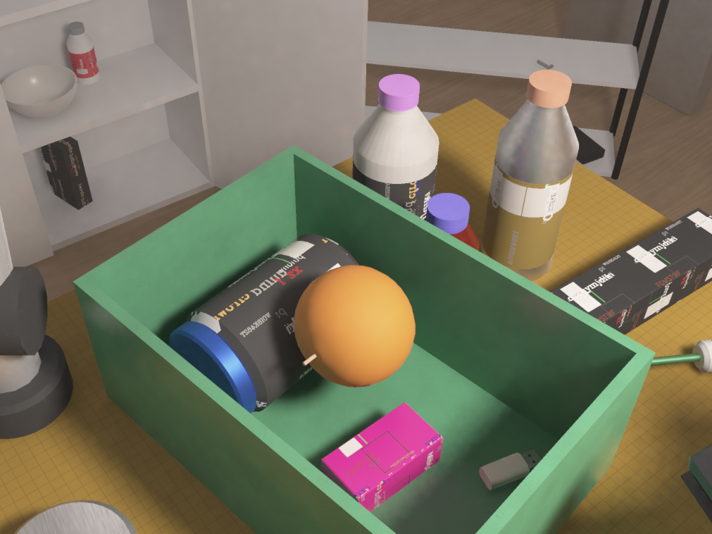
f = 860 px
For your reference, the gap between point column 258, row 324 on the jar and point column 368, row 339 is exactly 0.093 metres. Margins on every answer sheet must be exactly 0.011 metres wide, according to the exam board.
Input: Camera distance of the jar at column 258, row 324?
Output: 0.619 metres
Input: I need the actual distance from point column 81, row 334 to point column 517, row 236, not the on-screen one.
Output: 0.381 metres
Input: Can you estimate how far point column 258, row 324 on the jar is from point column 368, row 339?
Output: 0.093 metres
